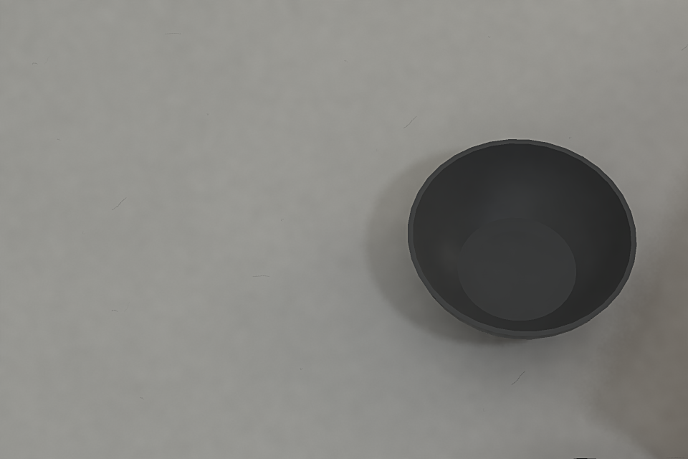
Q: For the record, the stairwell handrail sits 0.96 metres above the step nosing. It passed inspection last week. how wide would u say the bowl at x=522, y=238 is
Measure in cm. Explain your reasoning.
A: Distance ≈ 120.2 cm
Opposite edges: (408, 239), (636, 239)
Size in the image = 636 − 408 = 228 px
Focal length ≈ 2140 px
Actual size = distance × size in the image / focal length = 120.2 × 228 / 2140 = 12.8 cm
